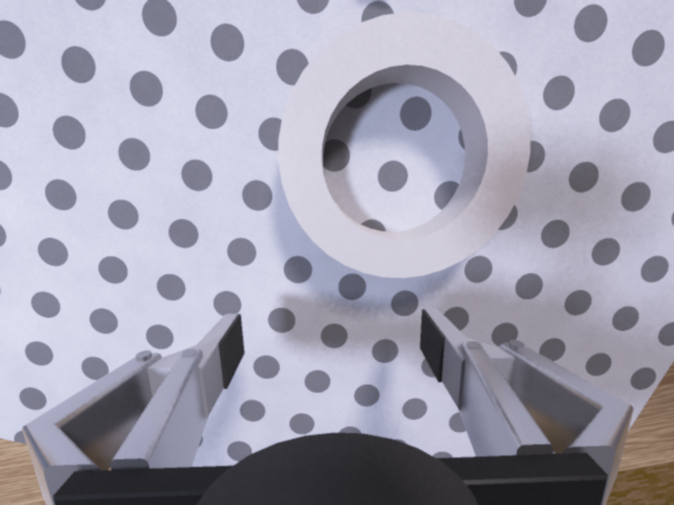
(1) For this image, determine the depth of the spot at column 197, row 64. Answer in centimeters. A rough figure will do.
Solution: approx. 15 centimetres
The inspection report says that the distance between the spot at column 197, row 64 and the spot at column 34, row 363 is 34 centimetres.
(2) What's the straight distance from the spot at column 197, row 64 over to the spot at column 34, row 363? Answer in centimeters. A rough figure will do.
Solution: 34 centimetres
